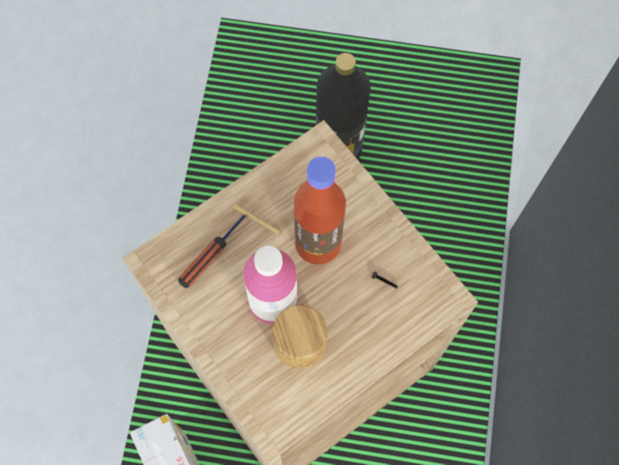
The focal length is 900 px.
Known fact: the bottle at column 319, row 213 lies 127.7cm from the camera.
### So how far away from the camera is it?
127.7cm

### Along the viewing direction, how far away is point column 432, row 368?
roughly 194.7cm

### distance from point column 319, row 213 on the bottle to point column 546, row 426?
roughly 132.5cm

